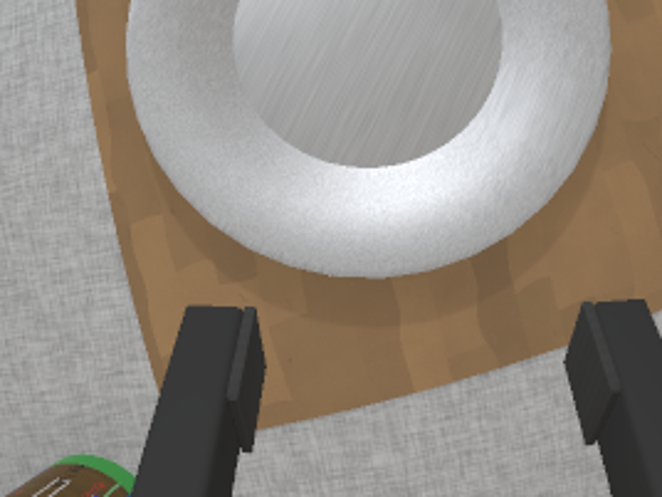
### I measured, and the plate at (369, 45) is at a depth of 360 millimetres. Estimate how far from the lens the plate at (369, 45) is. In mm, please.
360 millimetres

